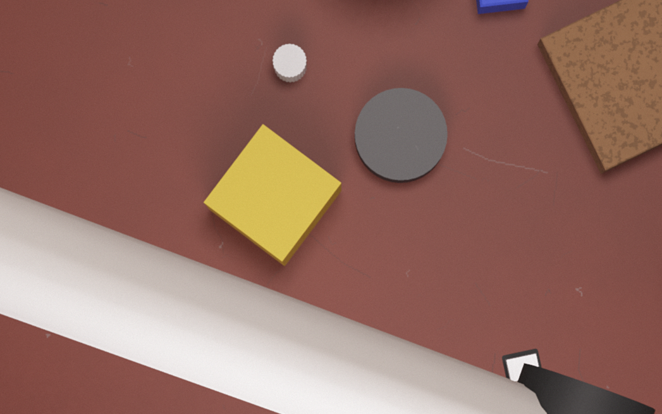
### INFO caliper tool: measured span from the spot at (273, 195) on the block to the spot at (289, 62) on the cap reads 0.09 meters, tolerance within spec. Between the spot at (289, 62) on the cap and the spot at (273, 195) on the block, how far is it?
0.09 meters

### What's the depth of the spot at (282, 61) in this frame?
around 1.38 meters

